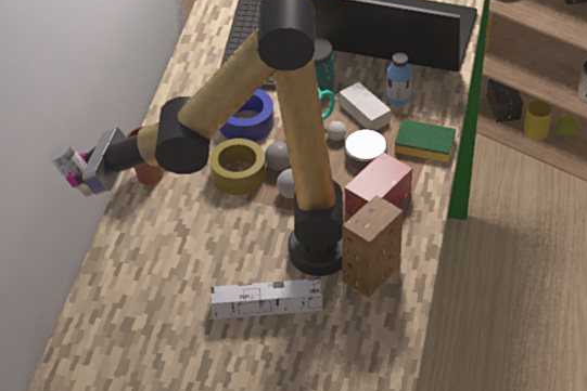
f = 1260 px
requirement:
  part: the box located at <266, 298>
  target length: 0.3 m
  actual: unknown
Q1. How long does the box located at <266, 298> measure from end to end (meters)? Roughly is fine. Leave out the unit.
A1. 0.2

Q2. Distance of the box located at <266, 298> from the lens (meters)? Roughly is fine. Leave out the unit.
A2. 2.2

